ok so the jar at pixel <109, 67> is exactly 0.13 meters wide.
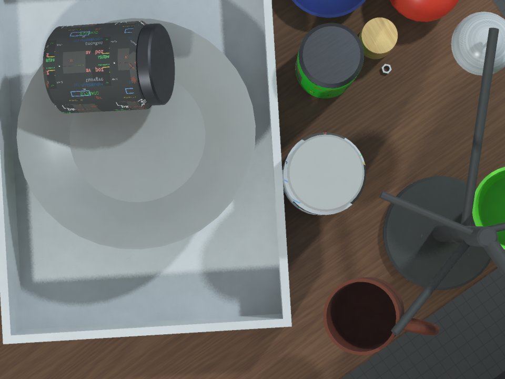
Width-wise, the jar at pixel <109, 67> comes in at 0.13 meters.
